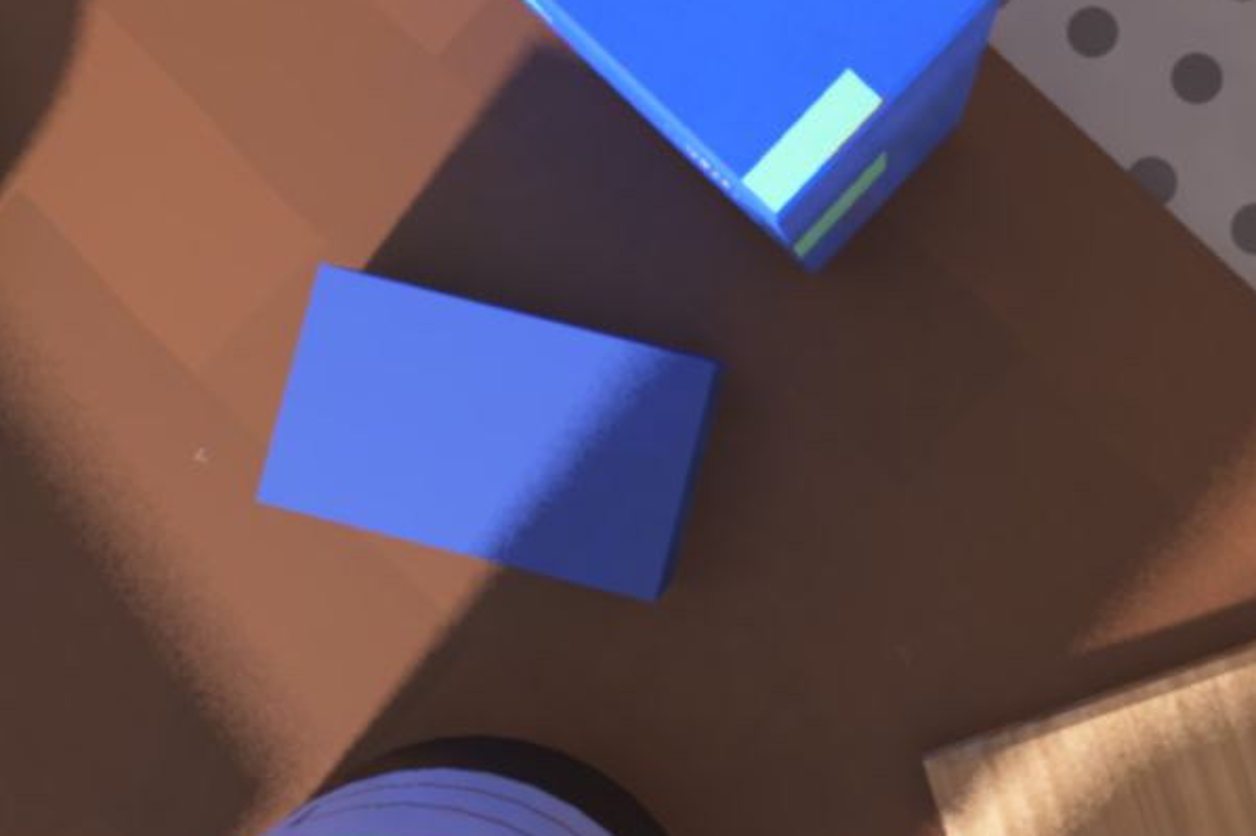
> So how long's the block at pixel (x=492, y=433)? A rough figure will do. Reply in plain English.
Approximately 6 centimeters.
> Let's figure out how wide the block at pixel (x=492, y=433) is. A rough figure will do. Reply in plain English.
I'd estimate 4 centimeters.
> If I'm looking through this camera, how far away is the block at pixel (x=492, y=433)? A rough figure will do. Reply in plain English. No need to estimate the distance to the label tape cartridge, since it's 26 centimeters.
43 centimeters or so.
